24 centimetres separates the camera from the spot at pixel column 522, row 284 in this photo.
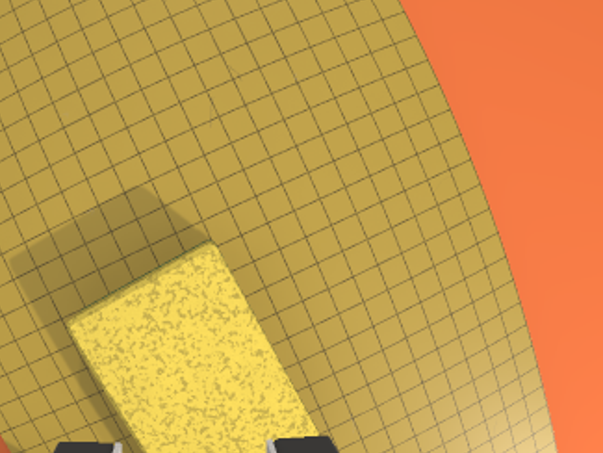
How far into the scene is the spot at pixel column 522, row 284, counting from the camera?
The spot at pixel column 522, row 284 has a depth from the camera of 24 centimetres.
